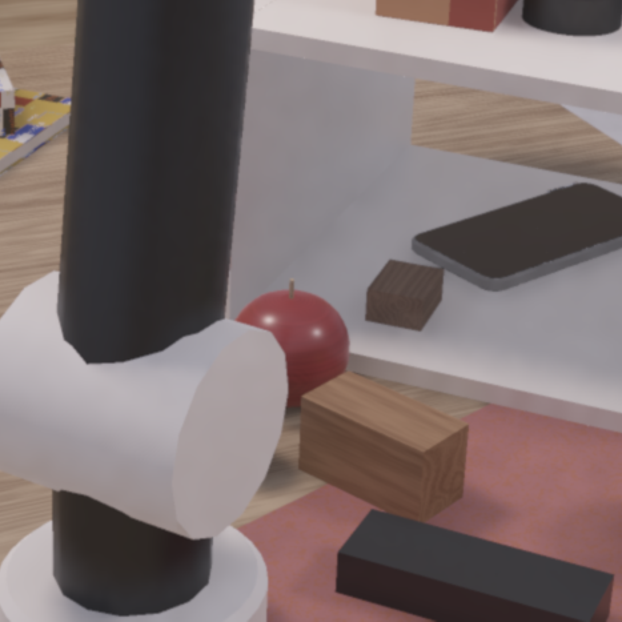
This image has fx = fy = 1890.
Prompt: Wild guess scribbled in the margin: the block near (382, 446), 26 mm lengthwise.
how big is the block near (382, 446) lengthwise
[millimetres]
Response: About 82 mm.

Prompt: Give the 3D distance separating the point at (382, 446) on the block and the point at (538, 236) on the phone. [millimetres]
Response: About 287 mm.

